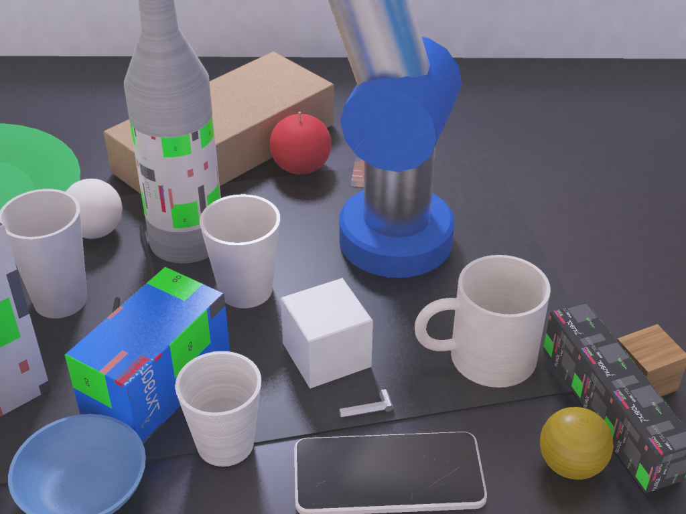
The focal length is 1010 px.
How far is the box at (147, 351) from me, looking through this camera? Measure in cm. Close to 80.4 cm.
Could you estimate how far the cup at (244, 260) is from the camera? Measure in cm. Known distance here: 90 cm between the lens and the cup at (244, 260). It's 90 cm, as stated.
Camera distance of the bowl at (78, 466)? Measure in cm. That's 80.6 cm.
